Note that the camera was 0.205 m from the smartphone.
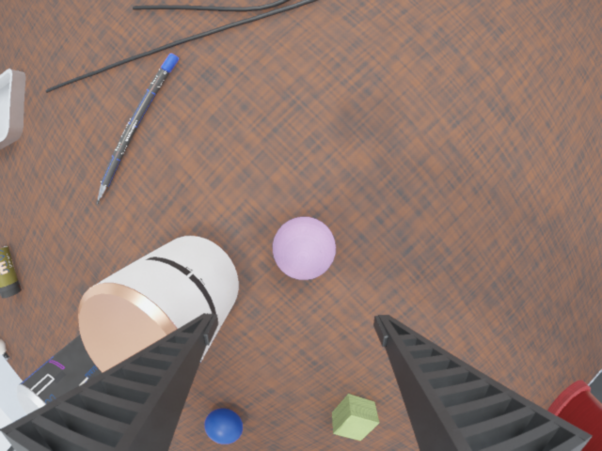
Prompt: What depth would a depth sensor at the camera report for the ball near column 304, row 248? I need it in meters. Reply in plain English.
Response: It's 0.176 m away.

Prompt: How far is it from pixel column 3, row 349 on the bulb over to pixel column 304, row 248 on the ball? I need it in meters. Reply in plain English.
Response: About 0.544 m, straight-line.

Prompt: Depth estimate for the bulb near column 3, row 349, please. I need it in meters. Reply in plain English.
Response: It's roughly 0.264 m from the lens.

